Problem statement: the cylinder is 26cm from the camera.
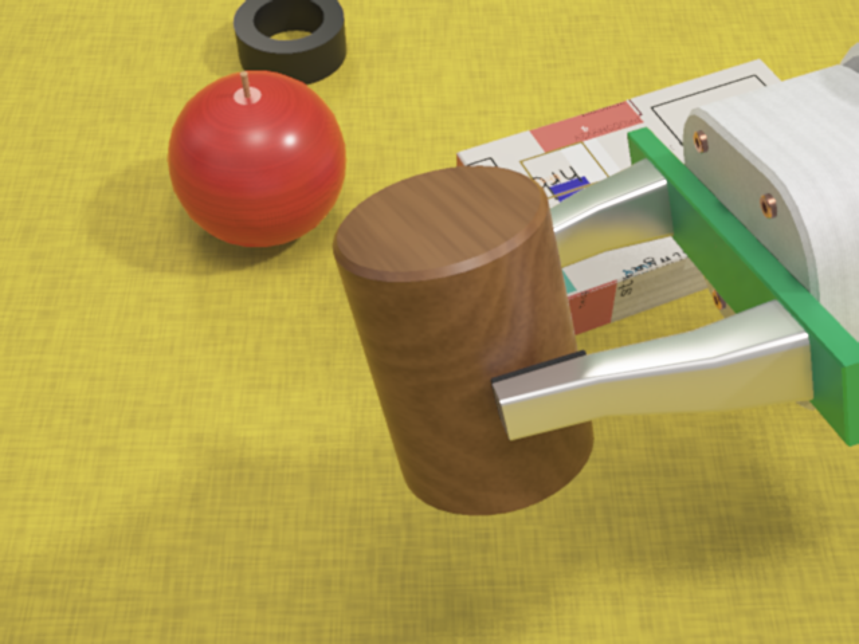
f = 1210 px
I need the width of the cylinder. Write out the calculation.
Distance from the camera ≈ 26.0 cm (as stated)
Edges: (368, 362), (571, 321)
Size in pixels = √((571 - 368)² + (362 - 321)²) = 207 px
Actual size = distance from the camera × size in pixels / focal length = 26.0 × 207 / 1210 = 4.4 cm
